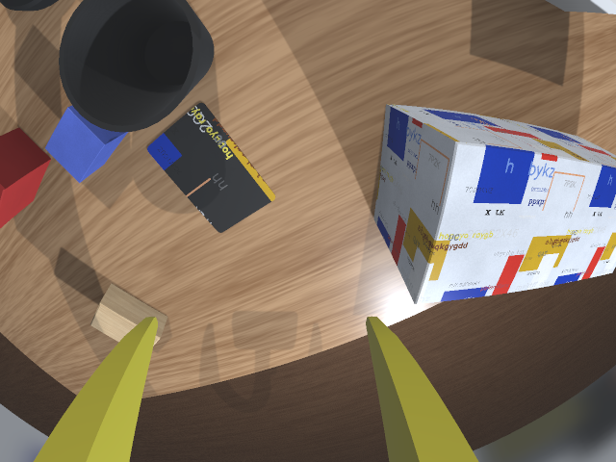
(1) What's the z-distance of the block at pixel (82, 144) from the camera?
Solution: roughly 5.9 inches
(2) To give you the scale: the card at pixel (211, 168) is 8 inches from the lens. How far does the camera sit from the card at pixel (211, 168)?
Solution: 8 inches
